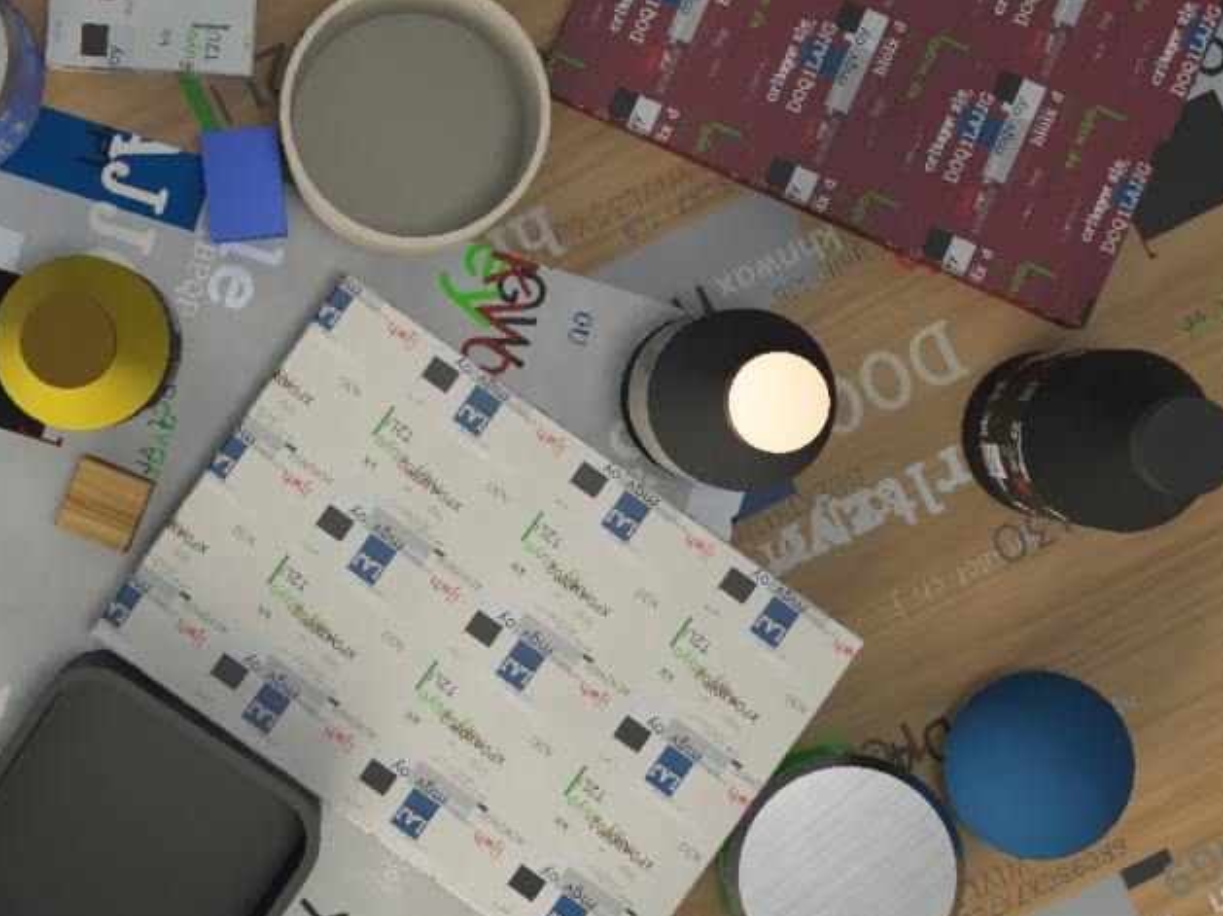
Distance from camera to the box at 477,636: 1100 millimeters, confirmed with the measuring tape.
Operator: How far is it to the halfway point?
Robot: 550 millimeters
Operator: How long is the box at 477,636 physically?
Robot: 189 millimeters
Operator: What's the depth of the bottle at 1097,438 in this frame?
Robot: 999 millimeters
